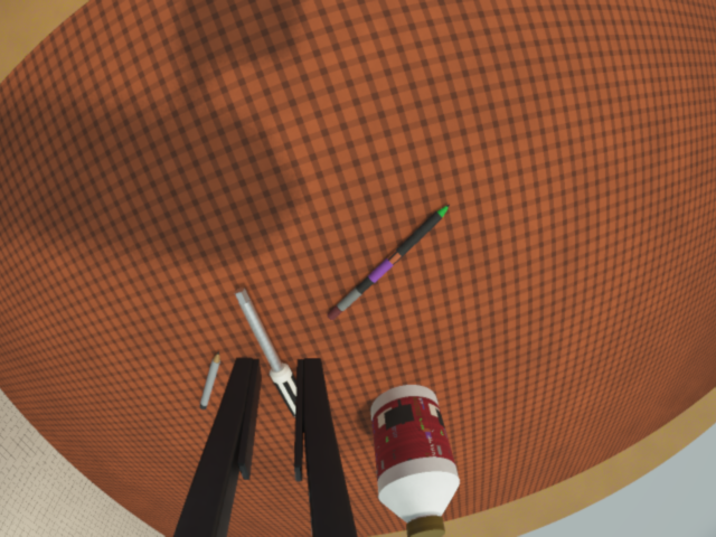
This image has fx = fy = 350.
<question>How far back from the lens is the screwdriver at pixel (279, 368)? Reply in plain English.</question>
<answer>I'd estimate 11.1 inches.</answer>
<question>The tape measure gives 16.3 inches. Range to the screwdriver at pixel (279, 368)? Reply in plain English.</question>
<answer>That's given as 16.3 inches.</answer>
